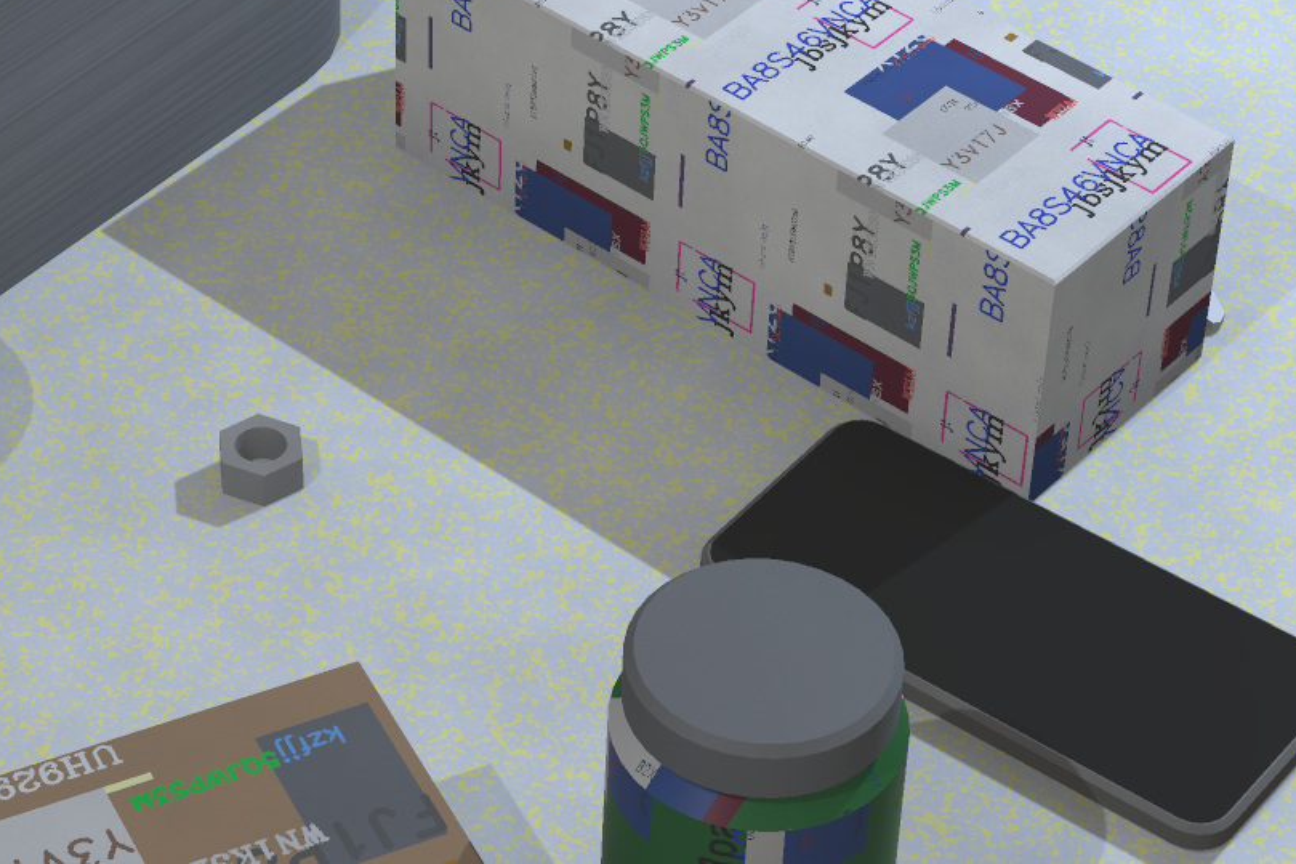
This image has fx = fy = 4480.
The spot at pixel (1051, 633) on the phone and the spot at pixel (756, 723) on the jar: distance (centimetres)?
17 centimetres.
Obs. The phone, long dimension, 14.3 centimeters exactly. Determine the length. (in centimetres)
14.3 centimetres.
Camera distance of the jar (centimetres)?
87.5 centimetres.
